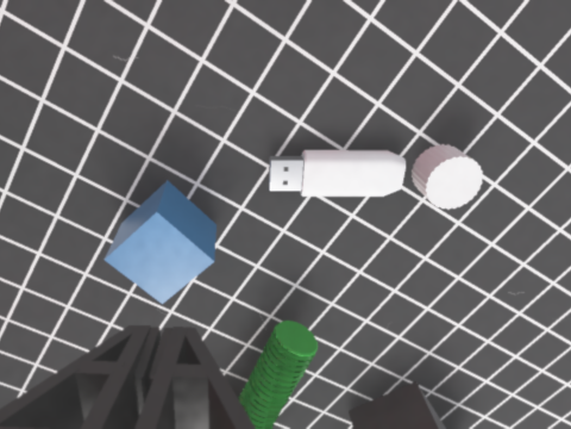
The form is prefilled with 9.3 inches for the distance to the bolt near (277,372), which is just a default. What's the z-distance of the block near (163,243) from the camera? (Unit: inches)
5.5 inches

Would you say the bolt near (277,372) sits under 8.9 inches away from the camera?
yes

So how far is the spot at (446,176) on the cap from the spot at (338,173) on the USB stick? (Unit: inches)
1.5 inches

